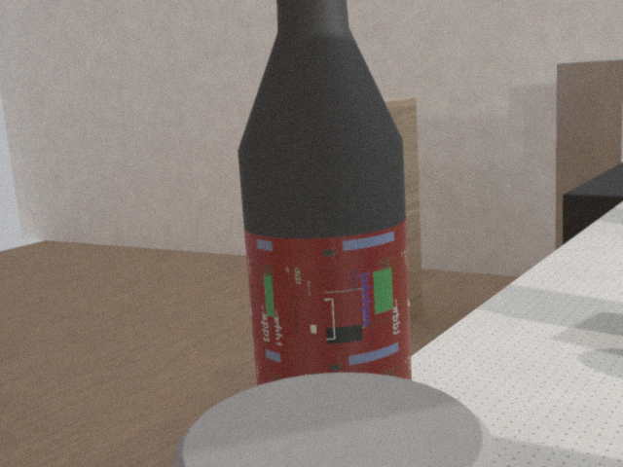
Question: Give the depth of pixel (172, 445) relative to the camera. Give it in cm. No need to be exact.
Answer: 199 cm.

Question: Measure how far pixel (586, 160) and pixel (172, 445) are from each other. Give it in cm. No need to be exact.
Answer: 181 cm.

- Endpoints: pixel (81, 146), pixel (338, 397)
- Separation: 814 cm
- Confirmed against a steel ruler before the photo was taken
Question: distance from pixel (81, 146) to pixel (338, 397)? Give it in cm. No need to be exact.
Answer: 814 cm.

